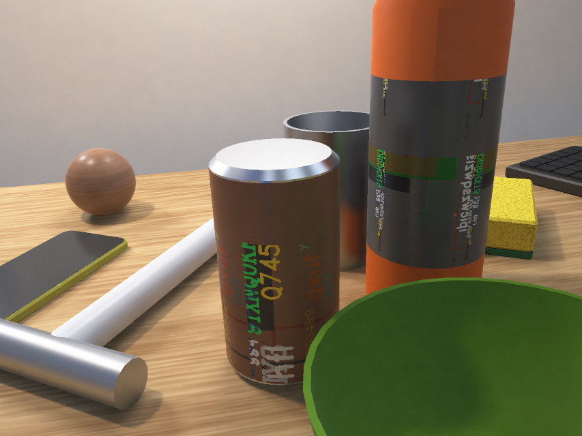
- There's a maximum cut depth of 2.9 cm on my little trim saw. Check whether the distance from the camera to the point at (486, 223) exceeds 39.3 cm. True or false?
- false
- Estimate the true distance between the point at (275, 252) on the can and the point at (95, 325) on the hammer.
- 13 cm
